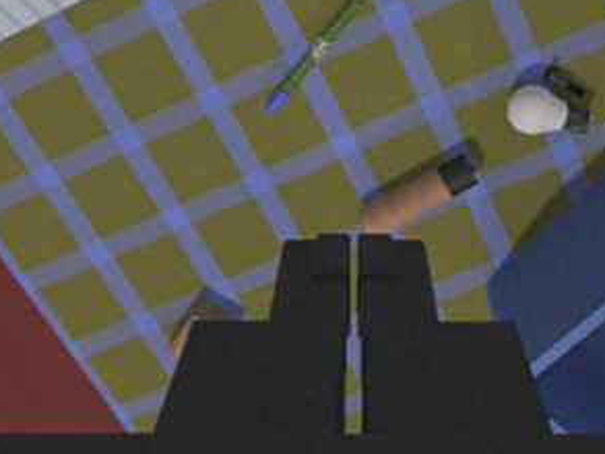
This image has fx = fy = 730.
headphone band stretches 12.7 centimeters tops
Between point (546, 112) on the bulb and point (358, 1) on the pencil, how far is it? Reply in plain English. About 10.7 centimeters apart.
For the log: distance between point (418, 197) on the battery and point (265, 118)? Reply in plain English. 9.1 centimeters or so.
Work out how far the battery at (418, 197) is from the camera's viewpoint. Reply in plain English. 38.3 centimeters or so.
